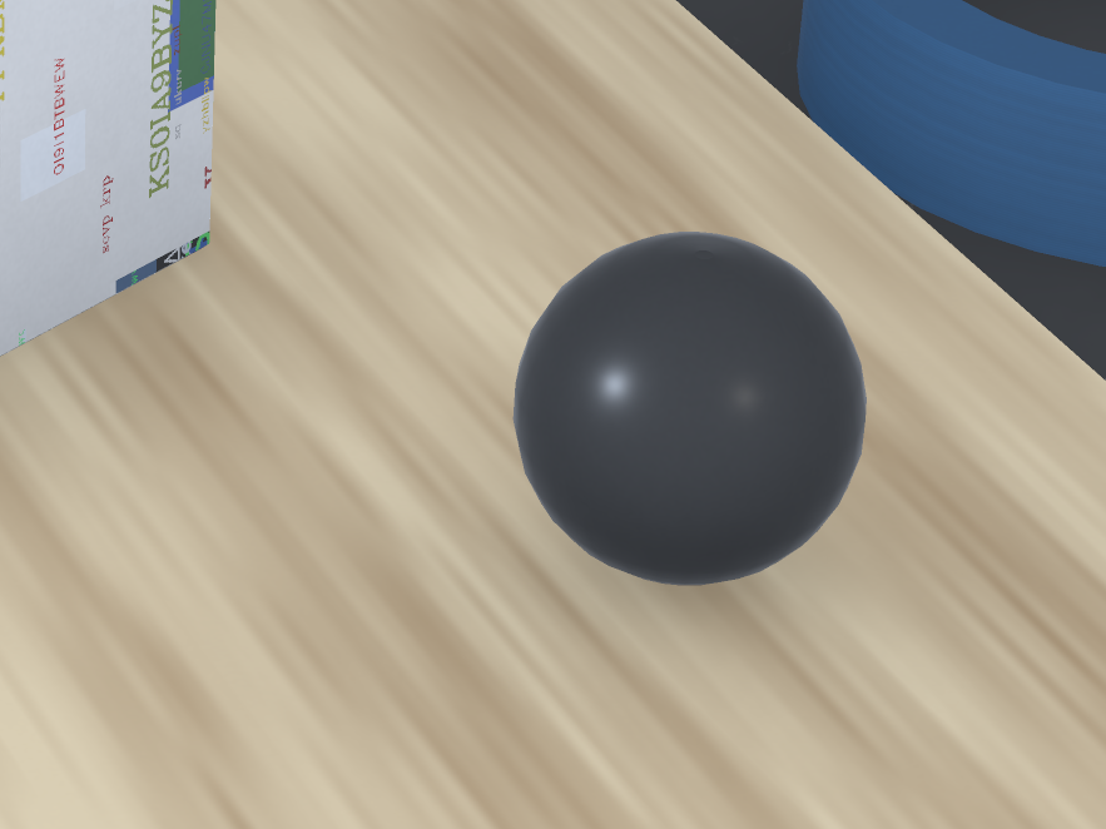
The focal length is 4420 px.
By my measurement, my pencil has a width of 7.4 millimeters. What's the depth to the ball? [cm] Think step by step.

Real size ≈ 3.7 cm
Opposite edges: (565, 283), (814, 532)
Size in the image = √((814 − 565)² + (532 − 283)²) = 352 px
Depth = focal length × real size / size in the image = 4420 × 3.7 / 352 = 46.5 cm
